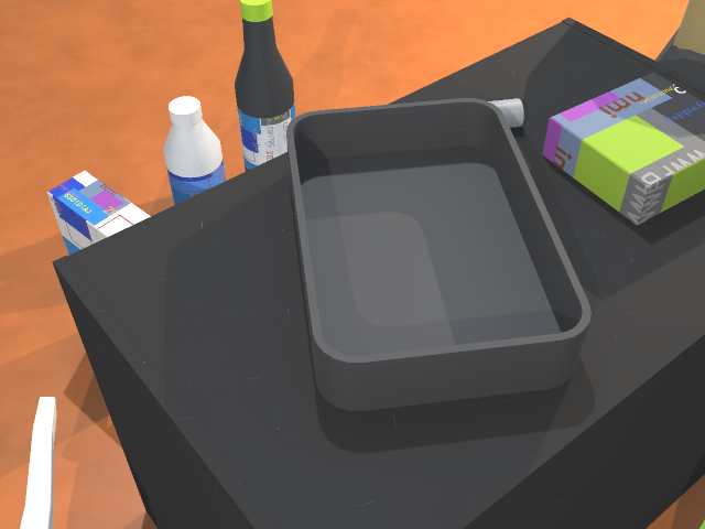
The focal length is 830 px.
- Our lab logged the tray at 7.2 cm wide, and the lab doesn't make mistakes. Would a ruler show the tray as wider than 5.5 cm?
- Yes
